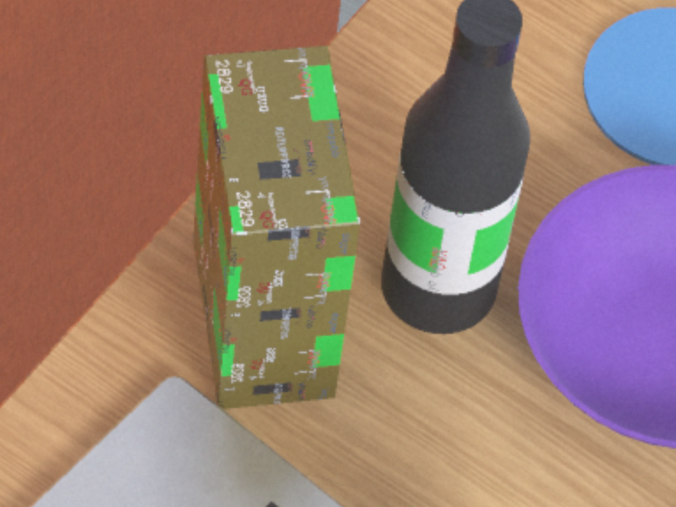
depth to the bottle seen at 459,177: 4.8 feet.
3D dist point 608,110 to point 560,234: 0.3 feet.
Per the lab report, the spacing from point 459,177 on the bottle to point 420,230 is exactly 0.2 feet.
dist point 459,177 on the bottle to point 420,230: 0.2 feet.
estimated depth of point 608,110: 6 feet.
